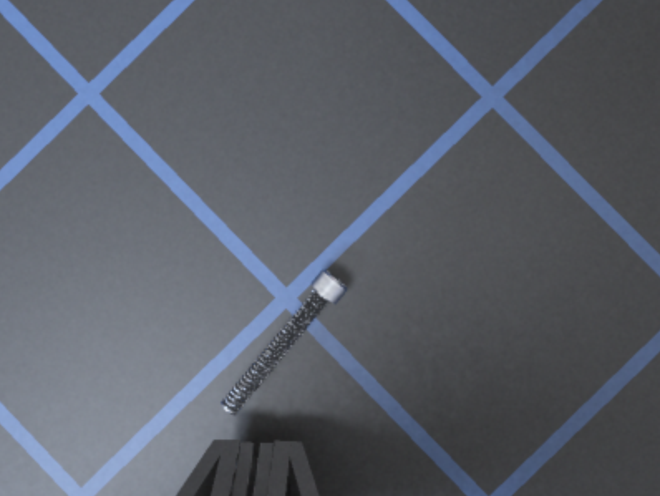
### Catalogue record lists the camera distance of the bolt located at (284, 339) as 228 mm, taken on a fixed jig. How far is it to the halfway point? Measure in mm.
114

